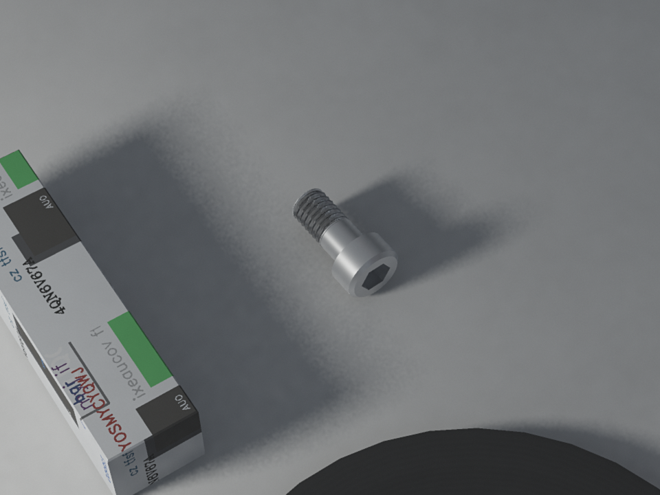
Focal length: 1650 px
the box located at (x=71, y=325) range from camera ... 77.1 cm
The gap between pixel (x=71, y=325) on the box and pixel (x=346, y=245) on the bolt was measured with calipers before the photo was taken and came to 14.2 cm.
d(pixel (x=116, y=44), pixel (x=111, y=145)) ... 7.2 cm
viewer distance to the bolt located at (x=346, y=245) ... 81.7 cm
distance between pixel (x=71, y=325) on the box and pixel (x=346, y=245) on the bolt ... 14.2 cm
